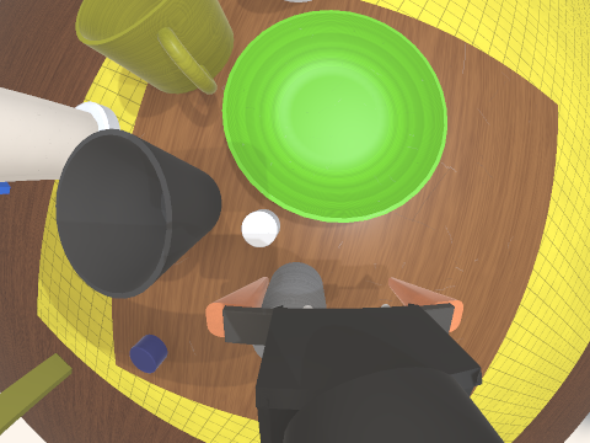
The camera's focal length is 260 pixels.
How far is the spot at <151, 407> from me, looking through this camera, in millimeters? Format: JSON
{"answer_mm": 248}

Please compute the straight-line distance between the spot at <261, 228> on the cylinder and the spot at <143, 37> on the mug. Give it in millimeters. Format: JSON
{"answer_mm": 151}

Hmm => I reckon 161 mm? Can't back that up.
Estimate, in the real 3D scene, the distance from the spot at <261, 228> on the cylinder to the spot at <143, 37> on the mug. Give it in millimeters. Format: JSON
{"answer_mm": 151}

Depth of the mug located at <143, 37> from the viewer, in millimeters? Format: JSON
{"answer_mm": 108}

